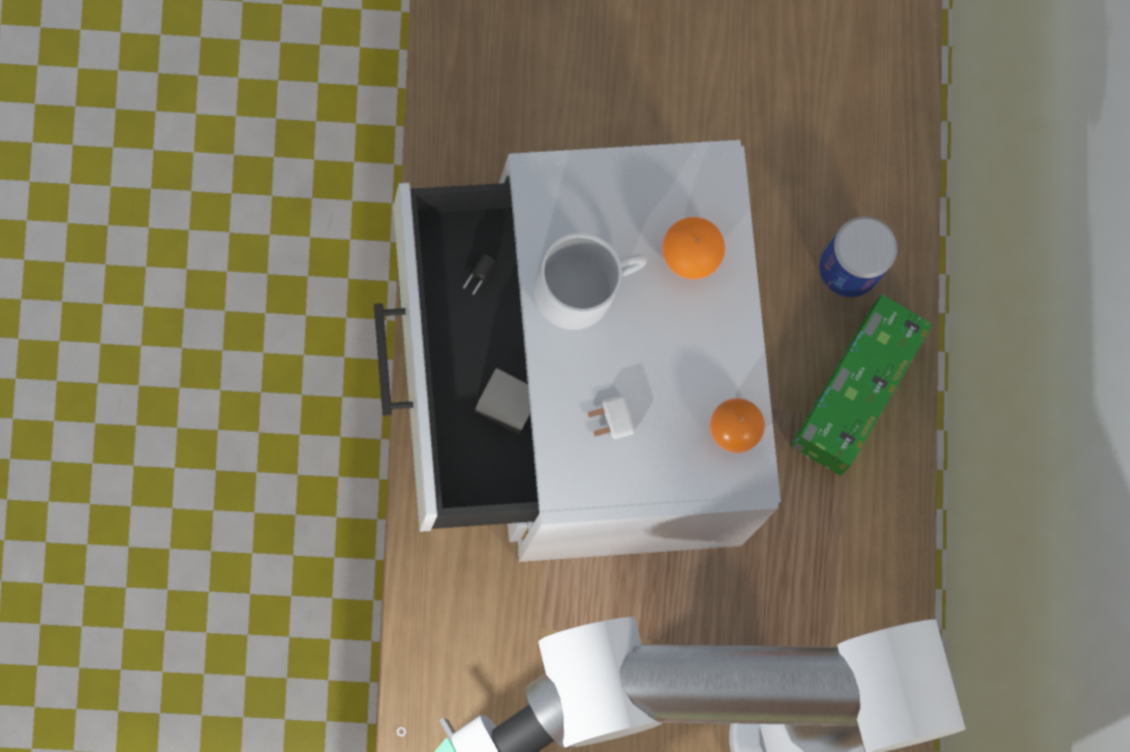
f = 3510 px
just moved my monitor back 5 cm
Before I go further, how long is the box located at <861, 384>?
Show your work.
Depth ≈ 412.2 cm
Edges: (817, 461), (906, 308)
Span in pixels = √((906 − 817)² + (461 − 308)²) = 177 px
Physical span = depth × span in pixels ÷ focal length = 412.2 × 177 ÷ 3510 = 20.8 cm
